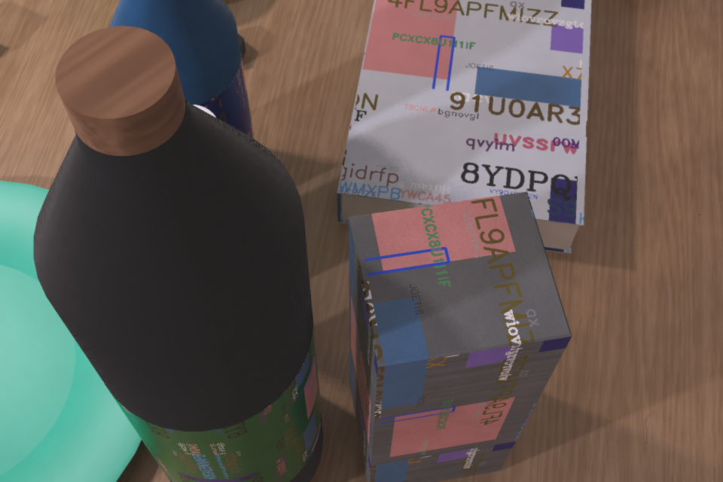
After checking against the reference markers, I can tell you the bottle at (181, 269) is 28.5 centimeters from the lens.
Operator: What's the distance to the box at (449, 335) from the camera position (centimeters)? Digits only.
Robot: 36.2
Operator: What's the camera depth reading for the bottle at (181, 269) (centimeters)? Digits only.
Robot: 28.5
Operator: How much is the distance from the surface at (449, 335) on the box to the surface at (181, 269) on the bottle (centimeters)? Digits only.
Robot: 12.3
